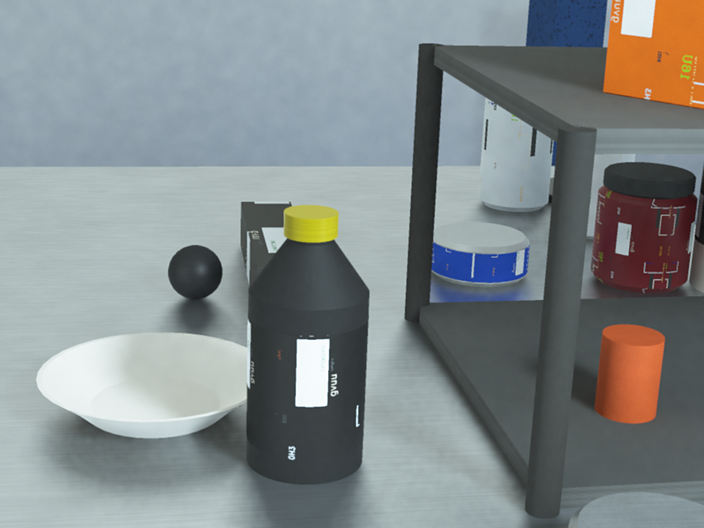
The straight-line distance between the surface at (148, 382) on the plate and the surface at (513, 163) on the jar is 56.5 cm.
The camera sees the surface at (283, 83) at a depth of 393.8 cm.
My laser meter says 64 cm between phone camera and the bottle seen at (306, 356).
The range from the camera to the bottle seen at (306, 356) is 64 cm.
